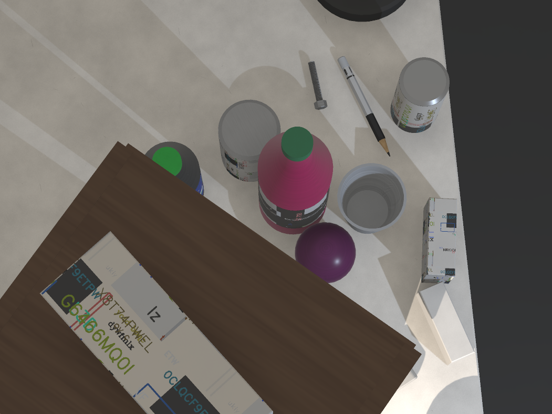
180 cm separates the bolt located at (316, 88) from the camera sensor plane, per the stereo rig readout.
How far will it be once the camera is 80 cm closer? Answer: 100 cm
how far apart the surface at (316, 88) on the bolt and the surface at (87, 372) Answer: 61.9 cm
